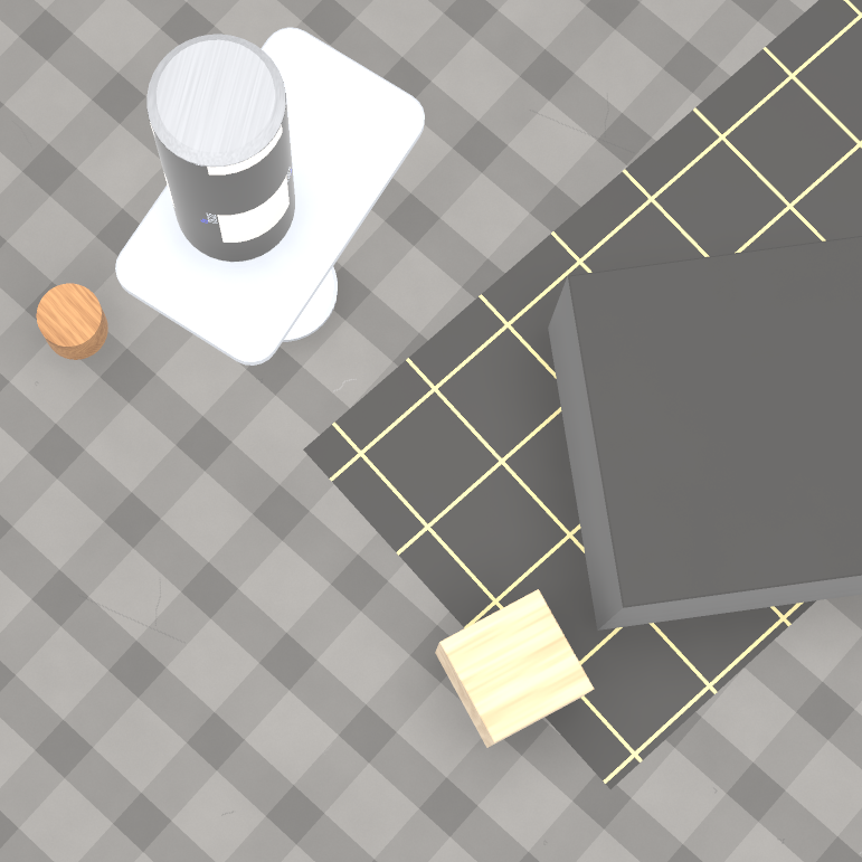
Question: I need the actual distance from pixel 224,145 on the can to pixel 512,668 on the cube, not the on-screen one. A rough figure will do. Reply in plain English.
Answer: Looks like 0.32 metres.

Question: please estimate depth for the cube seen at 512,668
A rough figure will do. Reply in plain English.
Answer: I'd say 0.95 metres.

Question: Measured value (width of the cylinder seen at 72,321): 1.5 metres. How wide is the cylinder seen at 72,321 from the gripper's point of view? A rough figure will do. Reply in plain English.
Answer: About 0.03 metres, going by the photo. Is 1.5 metres a typo?

